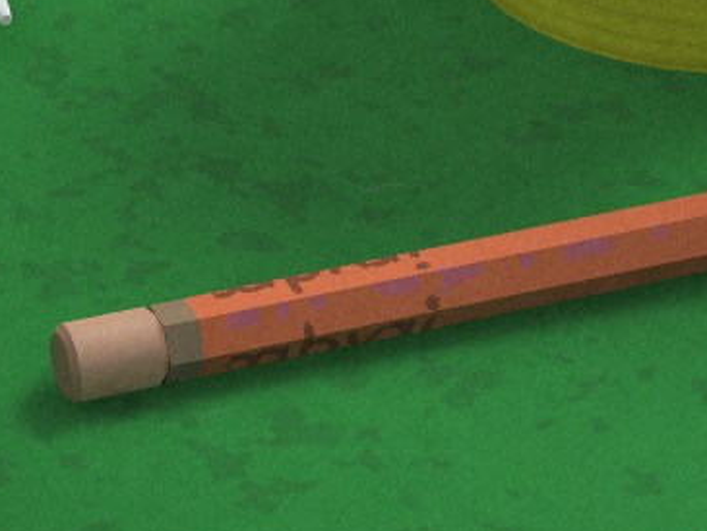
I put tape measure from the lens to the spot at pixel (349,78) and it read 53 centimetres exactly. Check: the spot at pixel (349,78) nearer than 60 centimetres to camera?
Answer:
yep
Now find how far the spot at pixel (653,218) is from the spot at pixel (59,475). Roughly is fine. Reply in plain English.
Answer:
A straight line from the spot at pixel (59,475) to the spot at pixel (653,218) would be 7 centimetres long.
